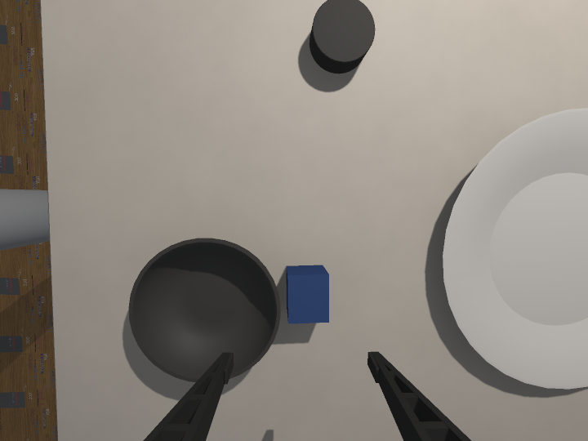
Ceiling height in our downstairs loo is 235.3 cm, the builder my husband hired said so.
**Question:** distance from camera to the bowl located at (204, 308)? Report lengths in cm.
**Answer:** 25.4 cm.

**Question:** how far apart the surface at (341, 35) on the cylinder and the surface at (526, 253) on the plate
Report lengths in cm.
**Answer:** 25.1 cm.

